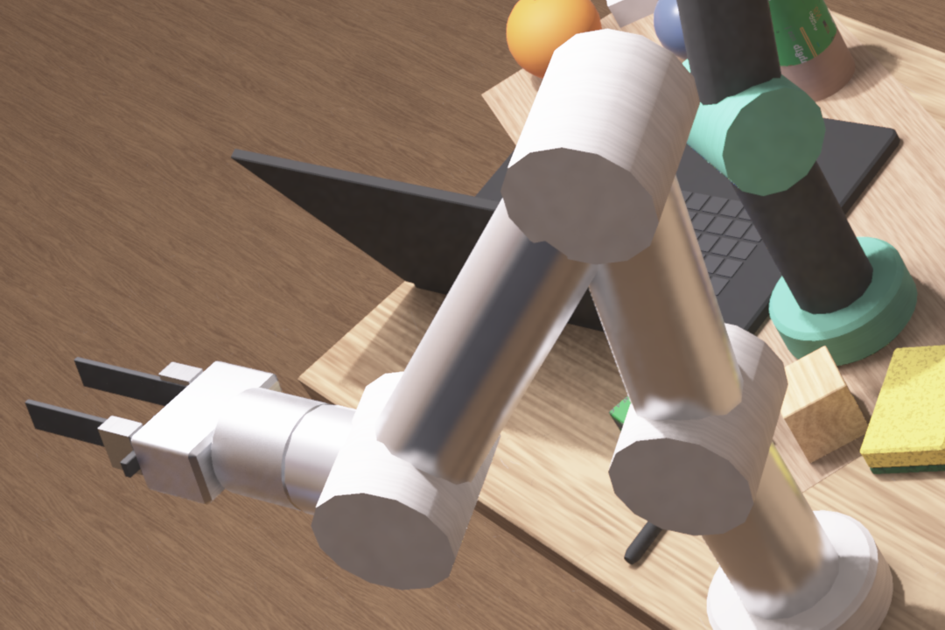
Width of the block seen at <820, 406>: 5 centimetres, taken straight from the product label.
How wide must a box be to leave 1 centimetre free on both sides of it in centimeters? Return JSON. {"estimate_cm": 7}
